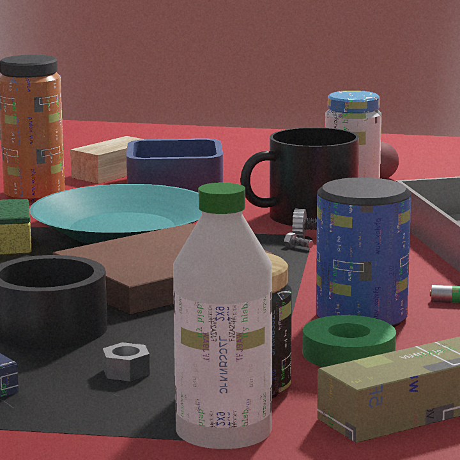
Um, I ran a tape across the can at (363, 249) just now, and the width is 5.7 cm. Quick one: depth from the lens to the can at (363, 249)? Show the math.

True size ~ 5.7 cm (given)
Edge pixels: (316, 250), (409, 253)
Apparent size = sqrt((409 - 316)**2 + (253 - 250)**2) = 93 px
Focal length ~ 1420 px
Depth = focal length * true size / apparent size = 1420 * 5.7 / 93 = 87.0 cm
